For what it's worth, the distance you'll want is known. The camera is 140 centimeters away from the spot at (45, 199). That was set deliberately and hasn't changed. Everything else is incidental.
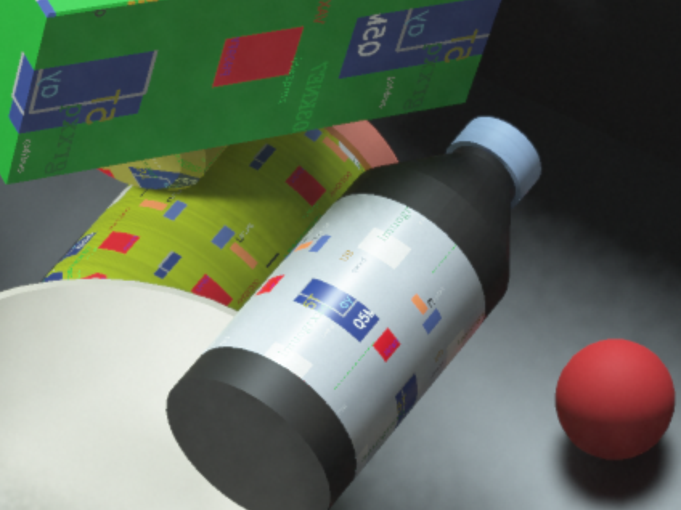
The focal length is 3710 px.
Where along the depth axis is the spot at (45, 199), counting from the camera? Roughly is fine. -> The range from the camera to the spot at (45, 199) is 140 centimeters.
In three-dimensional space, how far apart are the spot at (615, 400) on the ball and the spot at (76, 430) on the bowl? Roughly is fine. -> A string stretched from the spot at (615, 400) on the ball to the spot at (76, 430) on the bowl would measure 19 centimeters.
